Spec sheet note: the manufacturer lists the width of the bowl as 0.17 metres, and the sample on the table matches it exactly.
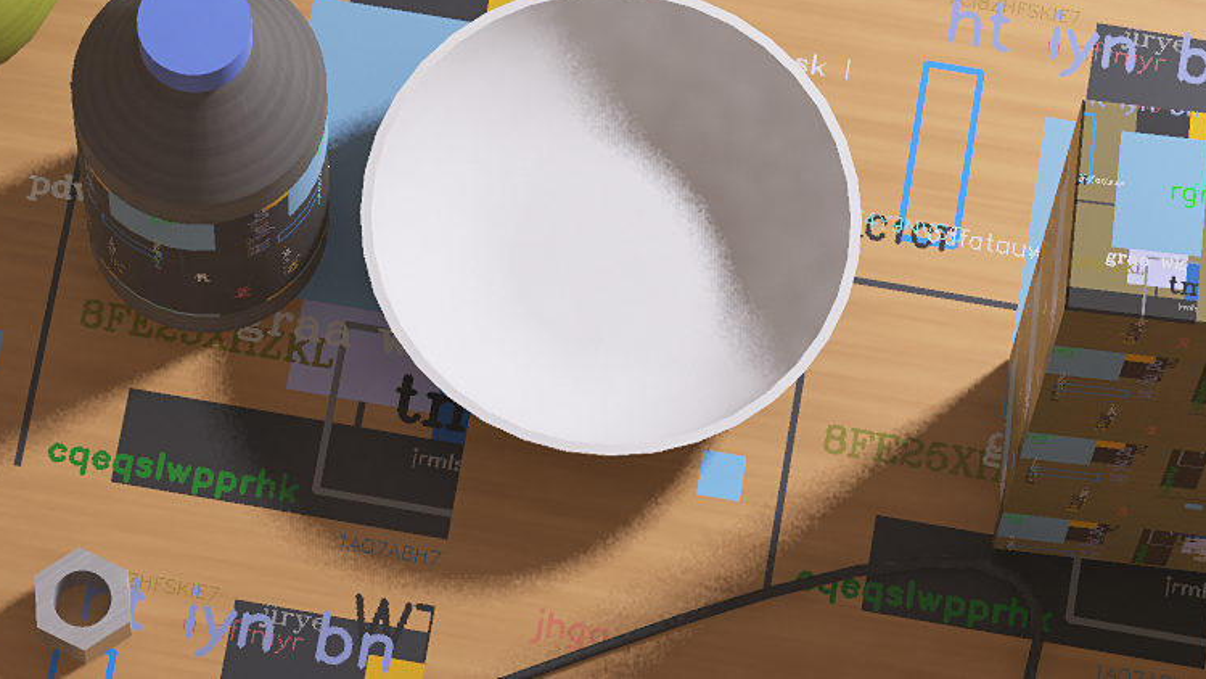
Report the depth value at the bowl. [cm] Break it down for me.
Real size ≈ 17.0 cm (as stated)
Edges: (387, 114), (836, 324)
Size in pixels = √((836 - 387)² + (324 - 114)²) = 496 px
Focal length ≈ 6580 px
Distance from the camera = focal length × real size / size in pixels = 6580 × 17.0 / 496 = 225.5 cm
